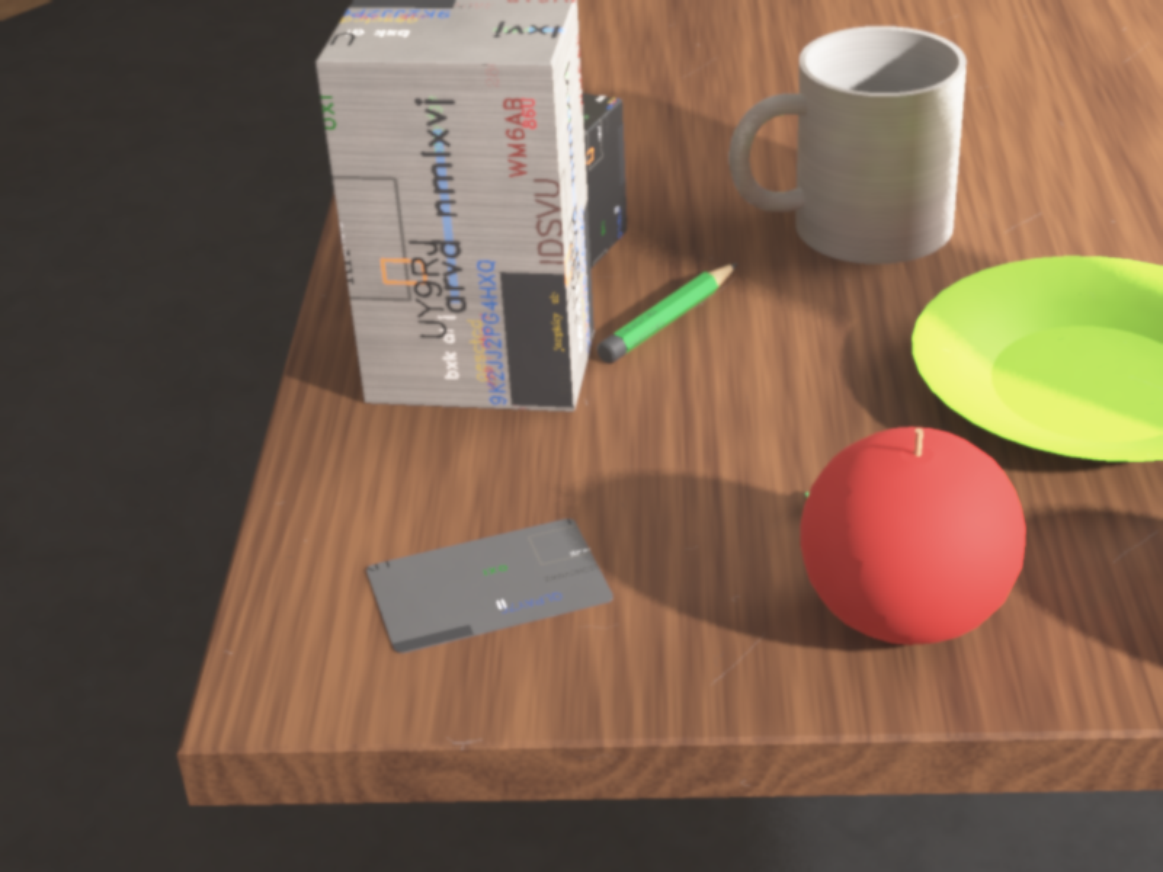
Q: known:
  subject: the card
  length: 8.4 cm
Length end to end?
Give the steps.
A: True size ≈ 8.4 cm (given)
No estimate is needed, so the answer is 8.4 cm.
